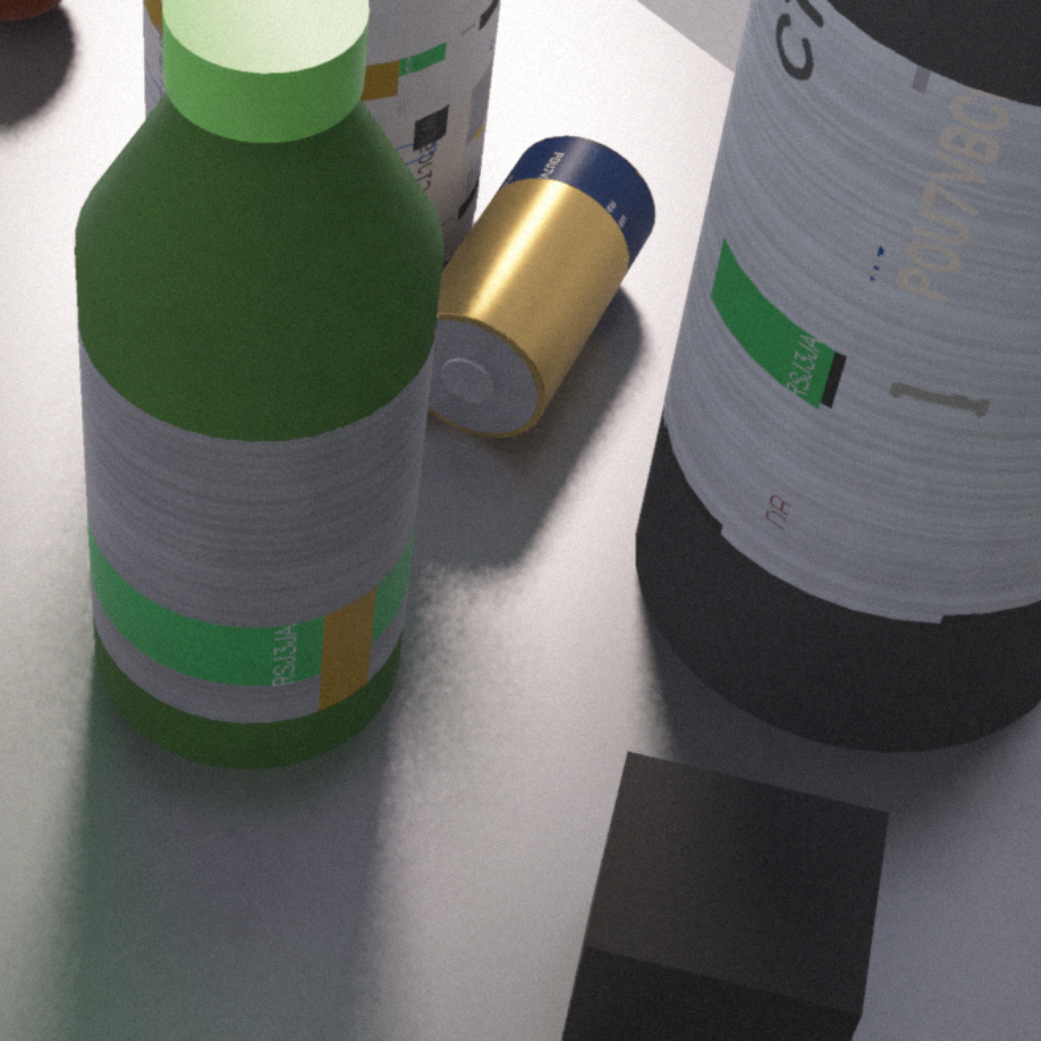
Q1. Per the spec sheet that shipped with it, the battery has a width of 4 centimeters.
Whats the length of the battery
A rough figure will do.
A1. 9 centimeters

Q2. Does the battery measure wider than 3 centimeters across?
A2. yep

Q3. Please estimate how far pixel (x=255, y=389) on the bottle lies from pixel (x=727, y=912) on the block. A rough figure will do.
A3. 14 centimeters

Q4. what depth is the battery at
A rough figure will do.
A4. 62 centimeters

